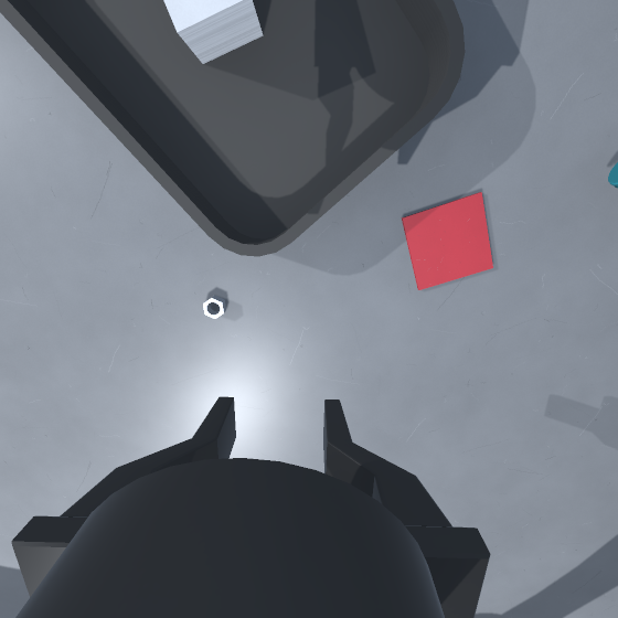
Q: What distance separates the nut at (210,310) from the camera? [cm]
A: 21.8 centimeters from the camera.
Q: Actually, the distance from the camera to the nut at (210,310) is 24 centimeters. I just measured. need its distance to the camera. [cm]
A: That's 24 centimeters.
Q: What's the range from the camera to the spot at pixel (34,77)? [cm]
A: That's 19.7 centimeters.
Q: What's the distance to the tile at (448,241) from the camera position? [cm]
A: The camera is 22.3 centimeters from the tile at (448,241).
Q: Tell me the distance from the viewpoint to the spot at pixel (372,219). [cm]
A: That's 22.1 centimeters.
